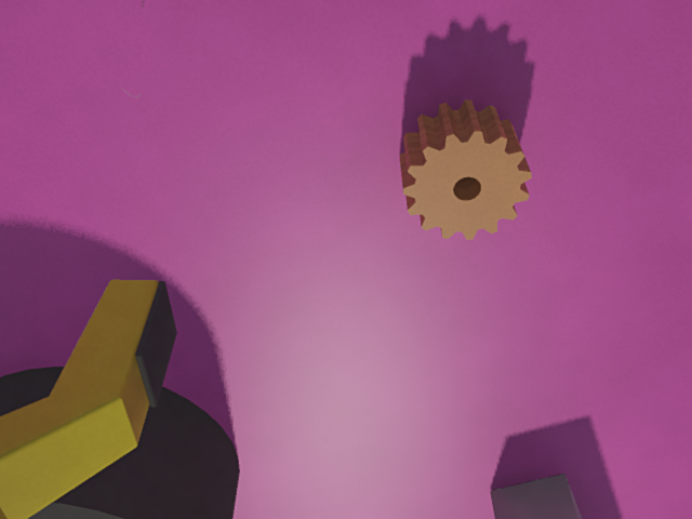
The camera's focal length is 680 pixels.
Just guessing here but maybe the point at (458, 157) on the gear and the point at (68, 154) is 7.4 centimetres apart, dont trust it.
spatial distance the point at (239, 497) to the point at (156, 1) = 19.1 centimetres.
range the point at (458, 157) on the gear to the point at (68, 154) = 9.8 centimetres.
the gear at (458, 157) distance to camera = 15.5 centimetres.
